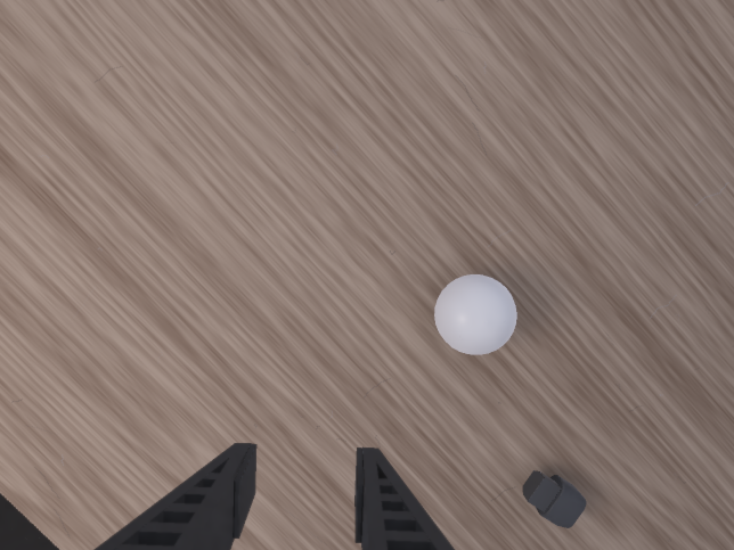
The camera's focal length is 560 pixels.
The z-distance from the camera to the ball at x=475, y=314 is 11 in.
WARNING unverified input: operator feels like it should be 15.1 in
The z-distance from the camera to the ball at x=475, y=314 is 11 in.
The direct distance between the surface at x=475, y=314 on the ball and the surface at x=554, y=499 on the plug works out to 4.9 in.
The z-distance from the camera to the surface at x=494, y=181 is 12.4 in.
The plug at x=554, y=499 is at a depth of 12.6 in.
